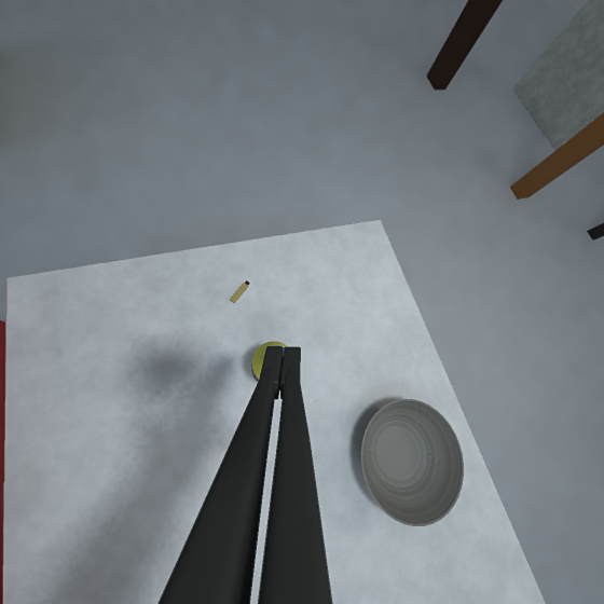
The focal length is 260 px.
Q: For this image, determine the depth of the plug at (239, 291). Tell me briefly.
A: Roughly 48.2cm.
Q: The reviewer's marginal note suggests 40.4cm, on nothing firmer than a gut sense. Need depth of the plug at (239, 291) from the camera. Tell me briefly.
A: Depth: 48.2cm.
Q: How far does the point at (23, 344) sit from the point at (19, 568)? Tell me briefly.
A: About 28.5cm apart.
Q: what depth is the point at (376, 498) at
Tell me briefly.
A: The point at (376, 498) sits about 37.8cm away.
